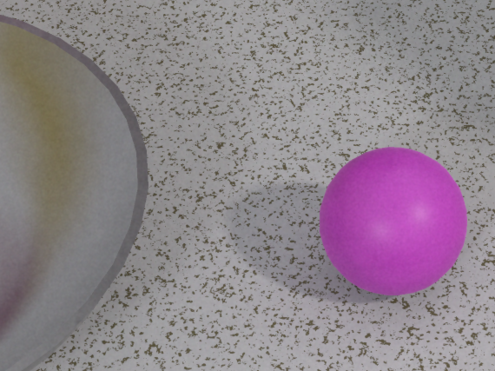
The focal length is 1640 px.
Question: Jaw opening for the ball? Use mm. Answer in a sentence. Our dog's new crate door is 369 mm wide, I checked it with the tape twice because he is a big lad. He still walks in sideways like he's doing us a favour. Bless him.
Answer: The ball has a width of 42 mm.

